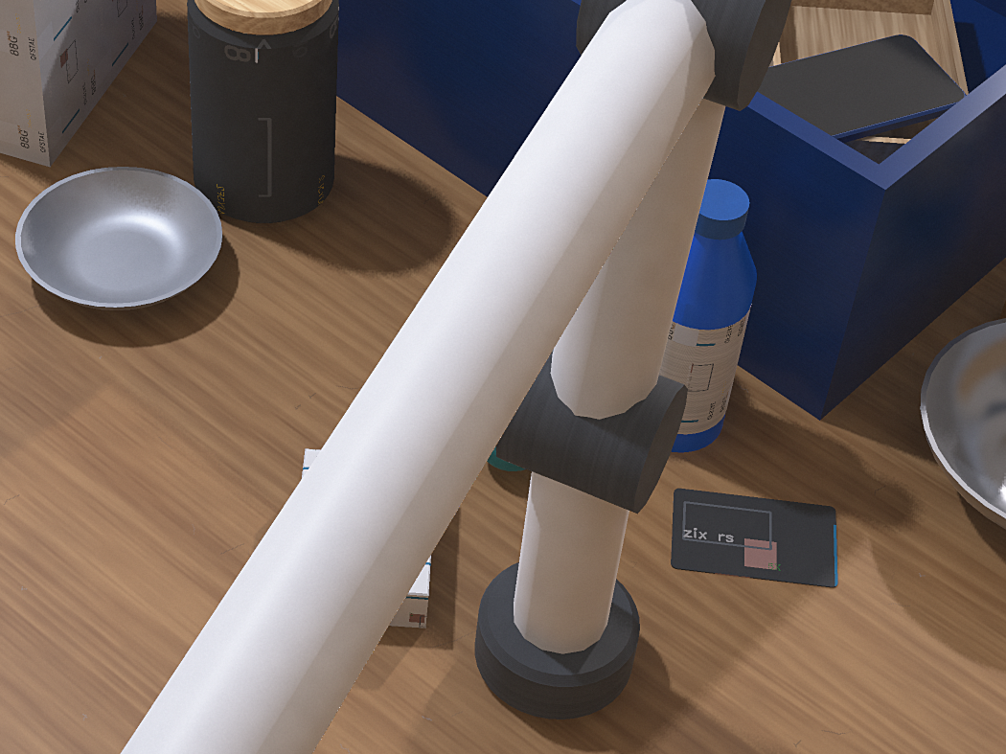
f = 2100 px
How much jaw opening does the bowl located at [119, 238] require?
11.5 cm
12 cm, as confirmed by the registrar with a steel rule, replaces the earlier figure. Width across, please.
12 cm
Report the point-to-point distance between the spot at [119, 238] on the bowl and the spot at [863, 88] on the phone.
47.5 cm
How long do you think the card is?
9 cm
